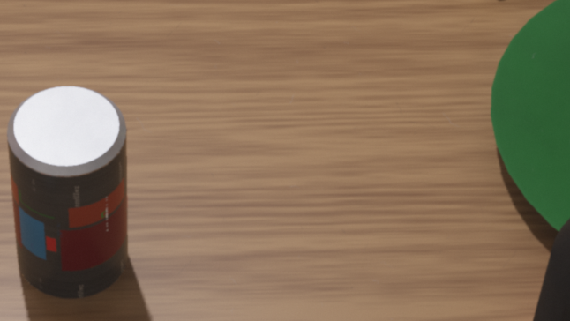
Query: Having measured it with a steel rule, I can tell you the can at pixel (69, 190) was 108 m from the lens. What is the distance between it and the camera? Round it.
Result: Roughly 108 cm. The 108 m figure must have the wrong number or unit.
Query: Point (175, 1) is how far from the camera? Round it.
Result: 132 cm
